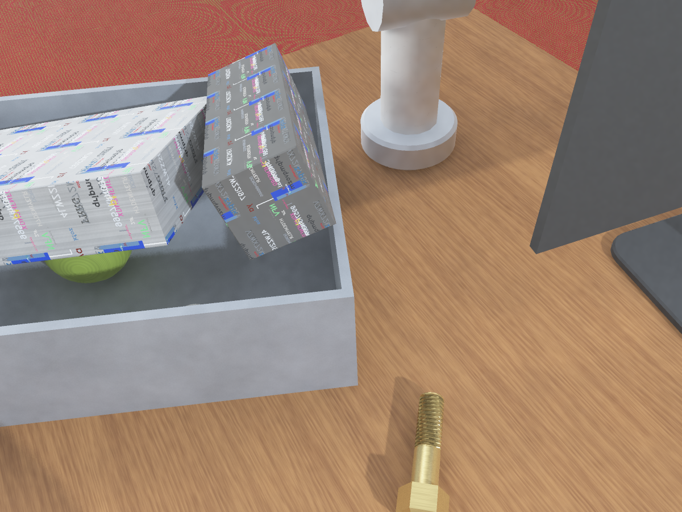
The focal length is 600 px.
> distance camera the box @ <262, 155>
400 mm
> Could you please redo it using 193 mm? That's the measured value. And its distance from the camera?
193 mm
